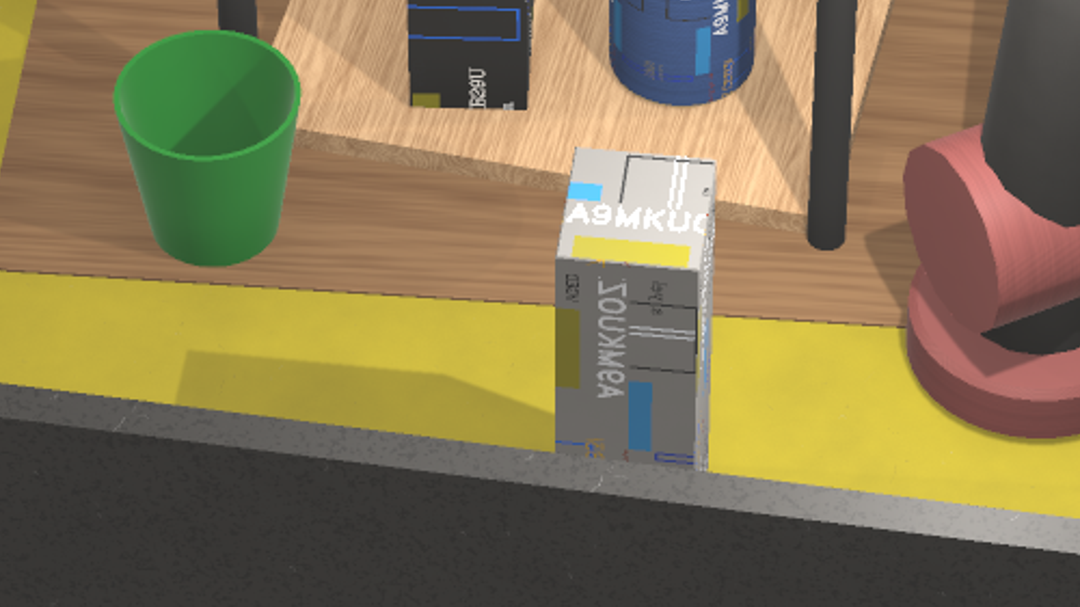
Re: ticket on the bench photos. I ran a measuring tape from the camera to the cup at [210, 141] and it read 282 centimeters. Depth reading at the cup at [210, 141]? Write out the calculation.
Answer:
Distance ~ 282.0 cm (as stated)
So the depth is 282.0 cm.
